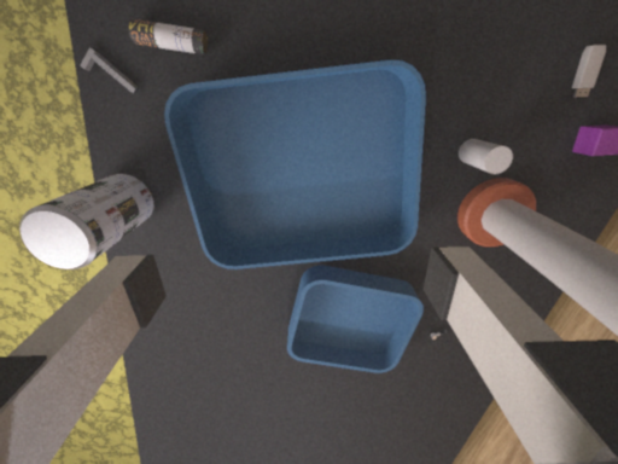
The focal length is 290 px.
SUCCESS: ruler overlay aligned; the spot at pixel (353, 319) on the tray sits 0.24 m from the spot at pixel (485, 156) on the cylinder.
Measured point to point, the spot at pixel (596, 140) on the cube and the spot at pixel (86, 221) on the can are 0.439 m apart.
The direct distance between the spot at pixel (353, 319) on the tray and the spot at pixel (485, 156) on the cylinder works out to 0.24 m.
